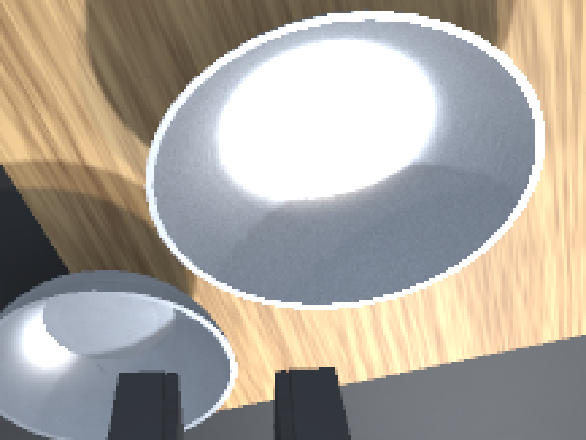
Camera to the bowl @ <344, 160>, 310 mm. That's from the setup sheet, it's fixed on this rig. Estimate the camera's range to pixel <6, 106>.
282 mm
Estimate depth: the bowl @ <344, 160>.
310 mm
